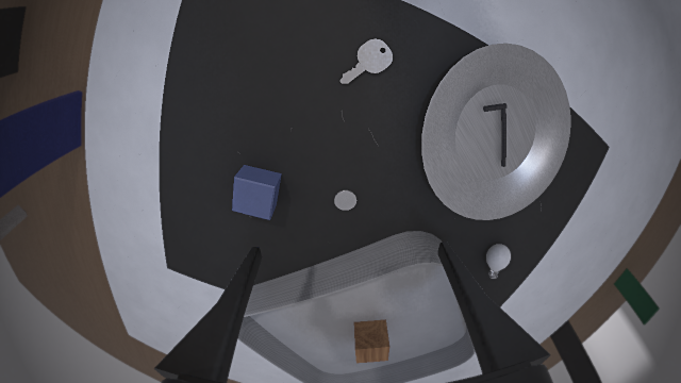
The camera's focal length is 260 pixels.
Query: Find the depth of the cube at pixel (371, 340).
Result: 26.9 cm
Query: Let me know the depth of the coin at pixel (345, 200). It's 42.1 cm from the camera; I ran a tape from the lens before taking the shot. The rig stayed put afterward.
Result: 42.1 cm
